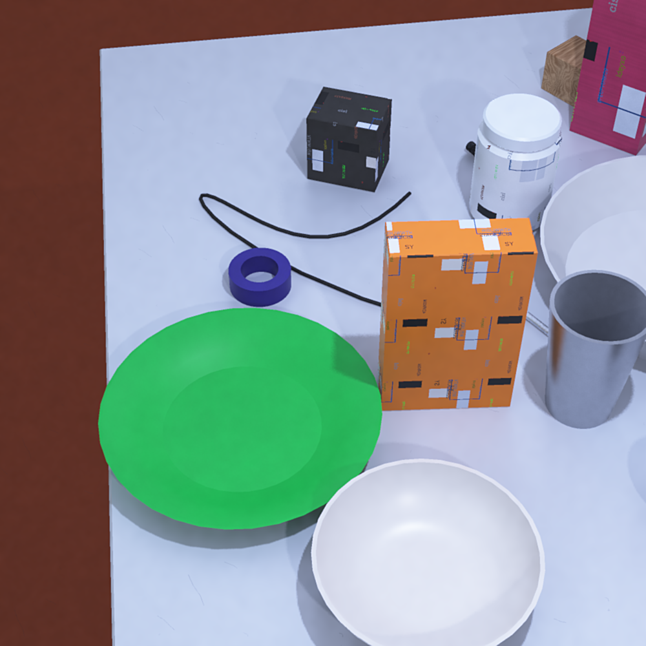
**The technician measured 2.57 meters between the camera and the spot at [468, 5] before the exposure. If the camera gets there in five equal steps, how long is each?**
0.514 meters

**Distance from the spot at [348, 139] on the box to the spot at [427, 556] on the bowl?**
0.405 meters

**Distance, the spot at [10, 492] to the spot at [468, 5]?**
1.525 meters

